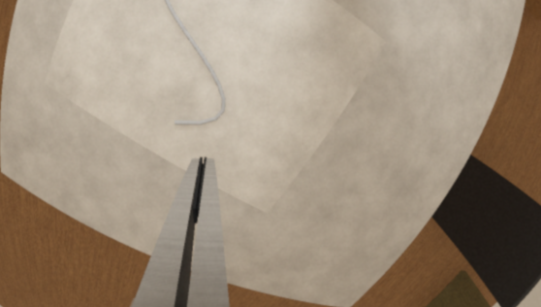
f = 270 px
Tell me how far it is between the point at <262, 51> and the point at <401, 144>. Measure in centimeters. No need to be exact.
approximately 27 cm
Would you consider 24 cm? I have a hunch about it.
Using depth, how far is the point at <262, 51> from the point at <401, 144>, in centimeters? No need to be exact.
approximately 27 cm
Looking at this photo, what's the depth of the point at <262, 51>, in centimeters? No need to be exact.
approximately 34 cm
